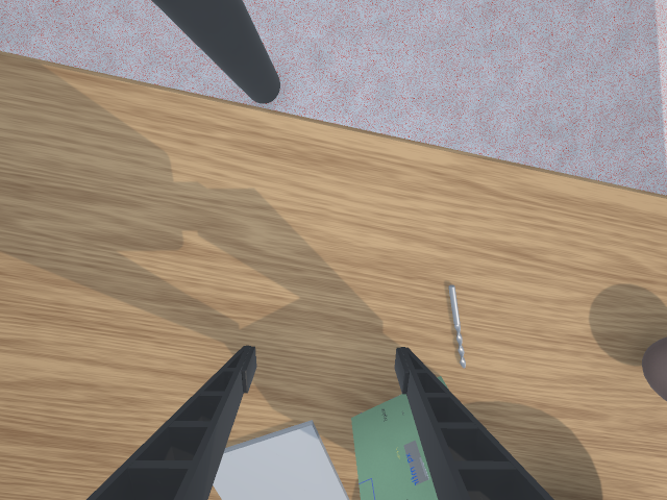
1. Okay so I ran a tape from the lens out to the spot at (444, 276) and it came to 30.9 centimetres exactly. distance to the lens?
Using the given value, 30.9 centimetres.
